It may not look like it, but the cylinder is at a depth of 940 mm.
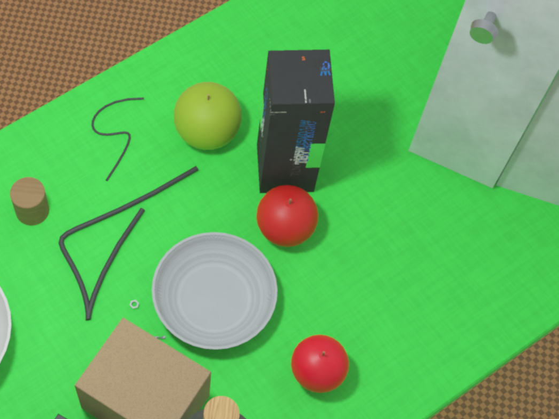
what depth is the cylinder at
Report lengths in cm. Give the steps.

Depth = 94.0 cm (given)
So the depth is 94.0 cm.
